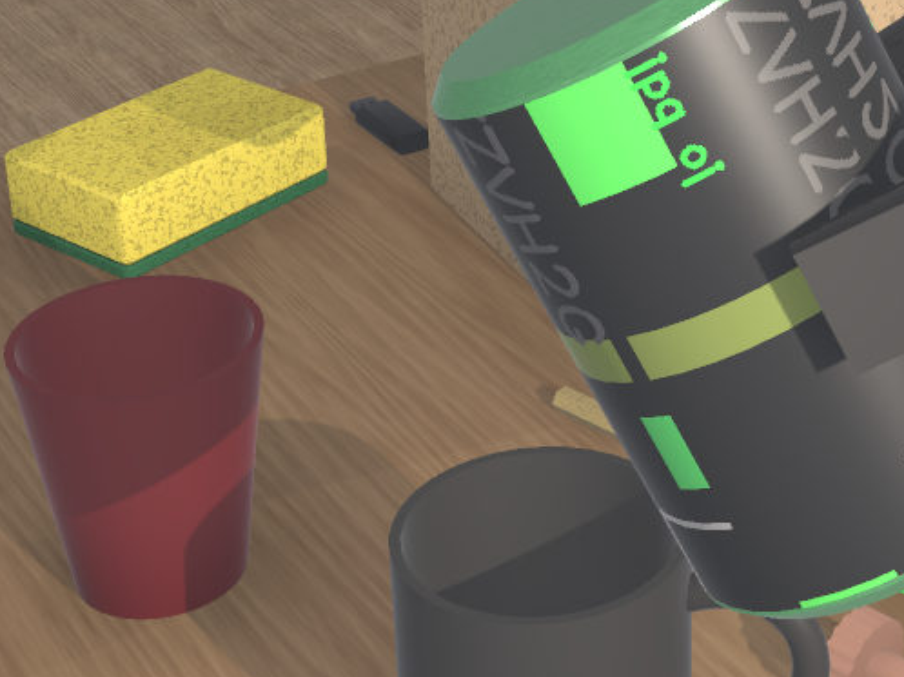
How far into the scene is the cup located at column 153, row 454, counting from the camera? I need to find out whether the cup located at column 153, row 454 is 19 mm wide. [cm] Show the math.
True size: about 6.4 cm
Edges: (41, 479), (256, 411)
Size in pixels = sqrt((256 - 41)^2 + (479 - 411)^2) = 225 px
Focal length: about 2160 px
Depth = focal length * true size / size in pixels = 2160 * 6.4 / 225 = 61.4 cm
